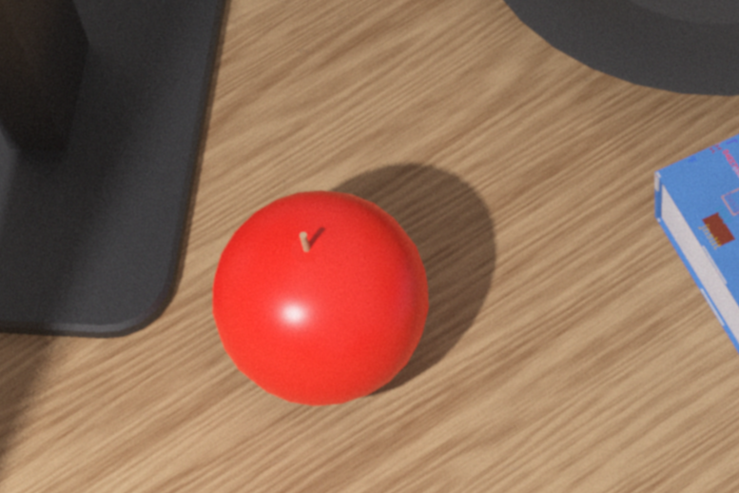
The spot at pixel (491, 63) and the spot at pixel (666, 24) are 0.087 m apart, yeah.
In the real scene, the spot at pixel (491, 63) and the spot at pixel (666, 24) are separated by 0.087 m, point to point.
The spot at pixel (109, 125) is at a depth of 1.084 m.
